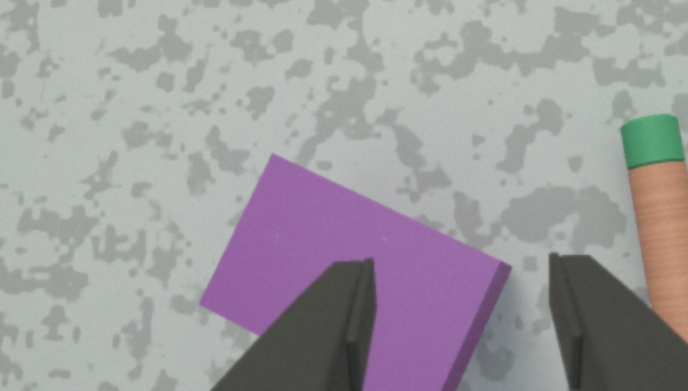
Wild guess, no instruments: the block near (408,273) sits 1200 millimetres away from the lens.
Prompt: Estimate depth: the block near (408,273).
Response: Around 186 millimetres

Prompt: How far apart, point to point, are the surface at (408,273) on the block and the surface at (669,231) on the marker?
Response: Around 83 millimetres

